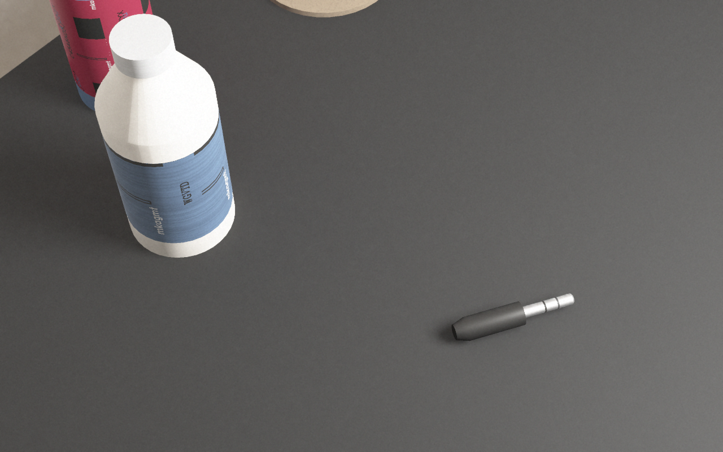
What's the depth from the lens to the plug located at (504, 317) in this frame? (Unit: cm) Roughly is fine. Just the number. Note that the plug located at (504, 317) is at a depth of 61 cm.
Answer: 61
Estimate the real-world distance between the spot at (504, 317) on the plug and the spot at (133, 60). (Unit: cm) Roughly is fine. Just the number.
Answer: 23
